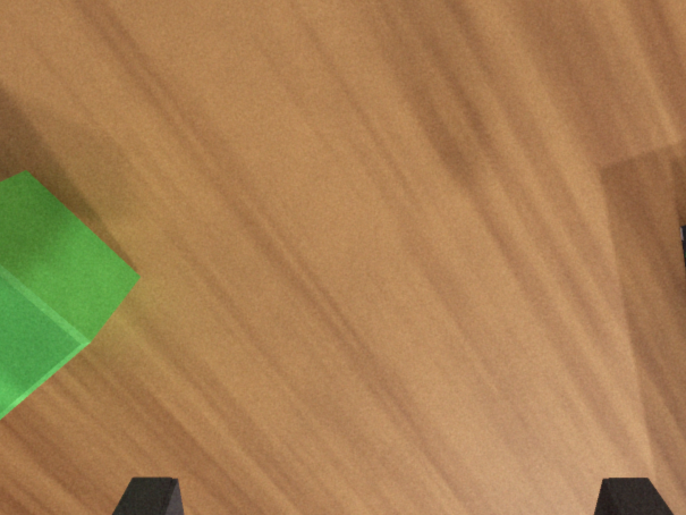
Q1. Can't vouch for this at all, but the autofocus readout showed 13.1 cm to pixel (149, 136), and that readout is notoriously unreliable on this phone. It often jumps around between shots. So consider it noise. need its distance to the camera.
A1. Roughly 15 cm

